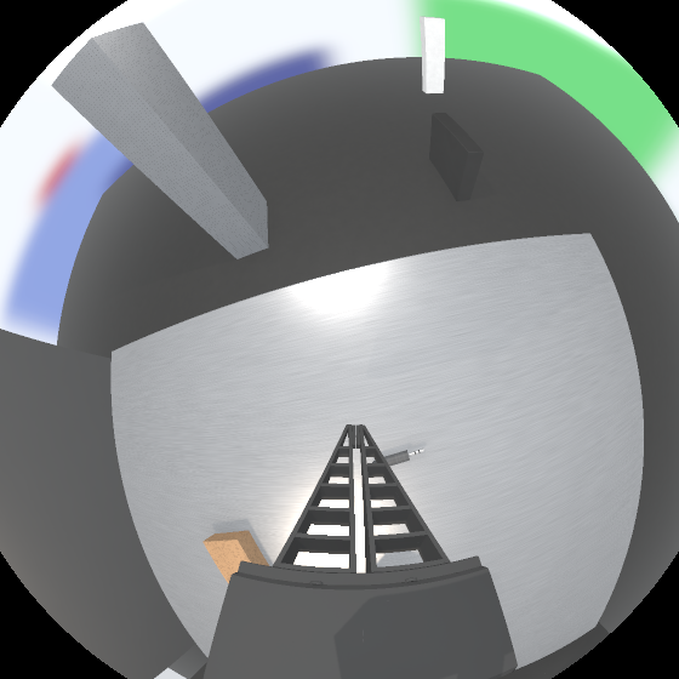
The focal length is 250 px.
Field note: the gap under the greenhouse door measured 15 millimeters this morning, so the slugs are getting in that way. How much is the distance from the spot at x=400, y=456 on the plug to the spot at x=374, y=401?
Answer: 52 millimeters
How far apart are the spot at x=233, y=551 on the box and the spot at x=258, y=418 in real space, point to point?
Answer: 151 millimeters
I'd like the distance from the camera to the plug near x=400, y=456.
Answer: 184 millimeters
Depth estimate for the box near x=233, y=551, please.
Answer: 172 millimeters
